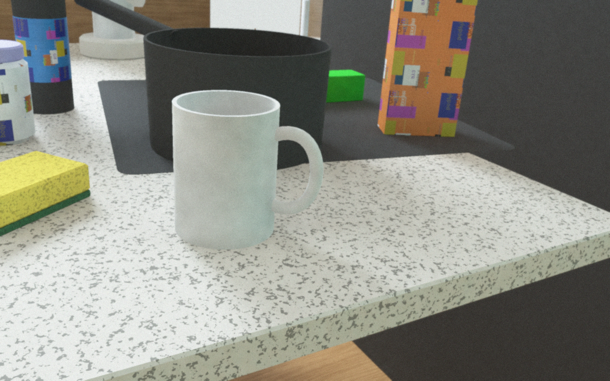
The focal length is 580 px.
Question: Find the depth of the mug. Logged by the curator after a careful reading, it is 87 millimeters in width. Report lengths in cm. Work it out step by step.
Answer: Physical span ≈ 8.7 cm (as stated)
Edges: (173, 170), (322, 167)
Span in pixels = √((322 − 173)² + (170 − 167)²) = 149 px
Distance from the camera = focal length × physical span / span in pixels = 580 × 8.7 / 149 = 33.9 cm
